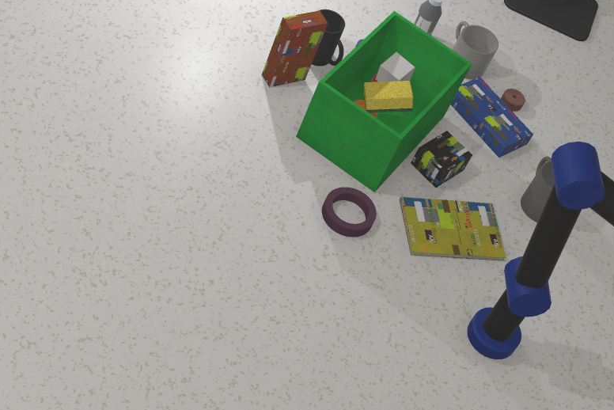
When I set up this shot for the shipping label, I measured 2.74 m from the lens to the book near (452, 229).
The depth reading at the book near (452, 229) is 2.74 m.
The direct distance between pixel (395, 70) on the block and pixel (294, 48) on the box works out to 0.21 m.
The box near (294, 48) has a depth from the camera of 2.78 m.
